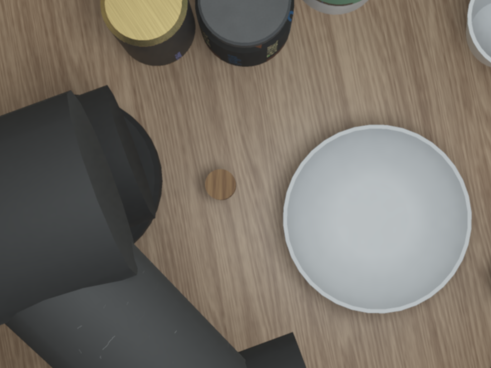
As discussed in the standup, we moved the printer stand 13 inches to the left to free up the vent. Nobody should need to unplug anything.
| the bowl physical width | 6 inches |
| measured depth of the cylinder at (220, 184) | 37 inches |
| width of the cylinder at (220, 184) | 1 inch |
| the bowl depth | 38 inches |
